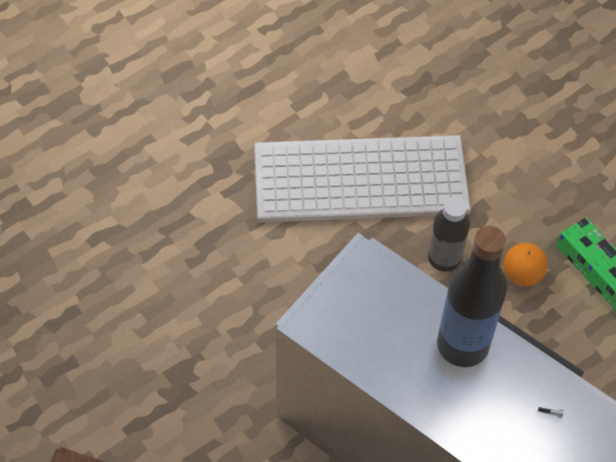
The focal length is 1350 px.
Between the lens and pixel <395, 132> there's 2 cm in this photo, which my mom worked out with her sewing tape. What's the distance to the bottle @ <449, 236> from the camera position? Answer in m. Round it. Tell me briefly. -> 1.8 m from the camera.
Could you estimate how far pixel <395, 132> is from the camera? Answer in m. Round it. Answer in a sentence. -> 2 cm can't be right. It looks like about 2 m.
